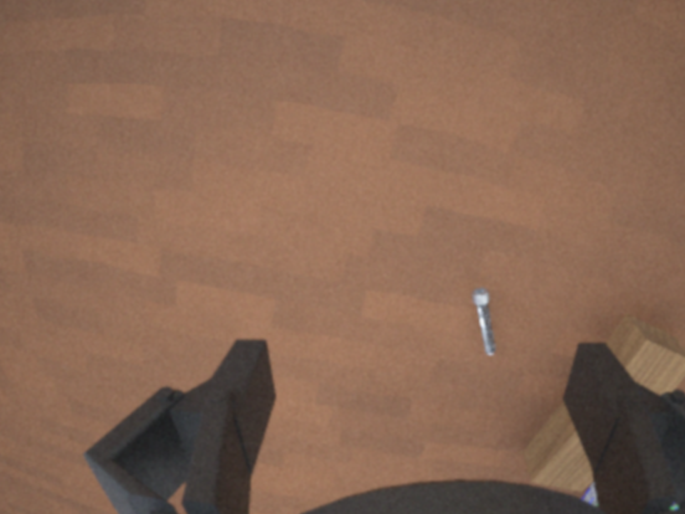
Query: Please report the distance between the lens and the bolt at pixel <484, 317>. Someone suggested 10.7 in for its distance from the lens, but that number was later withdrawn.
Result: ~9 in
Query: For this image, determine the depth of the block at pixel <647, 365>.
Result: ~8.3 in
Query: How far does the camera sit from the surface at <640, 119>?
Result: ~7.3 in
